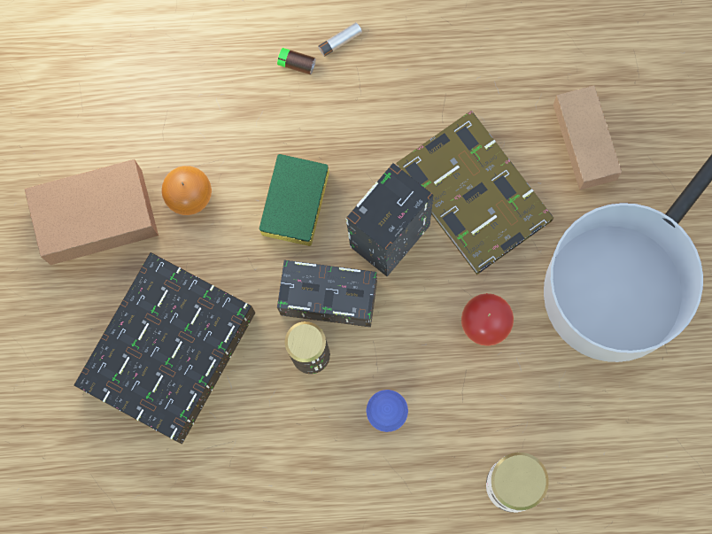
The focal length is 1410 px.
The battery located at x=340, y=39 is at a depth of 201 cm.
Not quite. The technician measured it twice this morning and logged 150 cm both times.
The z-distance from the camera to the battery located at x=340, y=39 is 150 cm.
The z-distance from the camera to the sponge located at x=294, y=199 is 145 cm.
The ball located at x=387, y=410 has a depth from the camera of 139 cm.
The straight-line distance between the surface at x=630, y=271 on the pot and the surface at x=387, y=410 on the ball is 30 cm.
